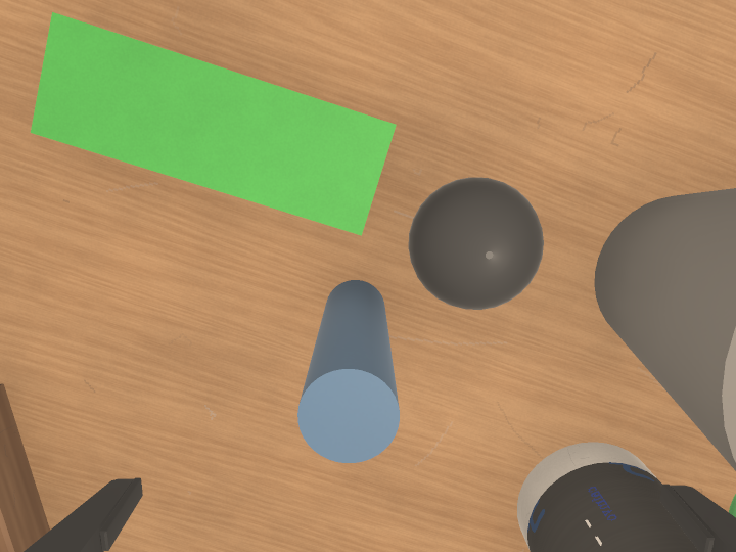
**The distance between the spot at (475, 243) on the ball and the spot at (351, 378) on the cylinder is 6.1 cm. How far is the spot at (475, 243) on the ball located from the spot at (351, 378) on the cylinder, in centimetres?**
6.1 cm

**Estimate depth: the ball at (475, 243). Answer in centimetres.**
15.6 cm

